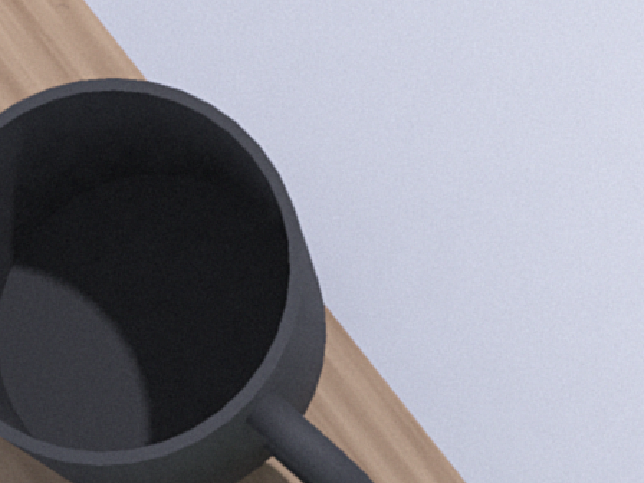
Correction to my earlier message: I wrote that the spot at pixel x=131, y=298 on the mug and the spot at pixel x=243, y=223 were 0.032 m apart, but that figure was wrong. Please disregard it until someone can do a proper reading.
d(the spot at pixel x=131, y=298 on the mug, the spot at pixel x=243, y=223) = 0.035 m.
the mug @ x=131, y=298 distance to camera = 0.676 m.
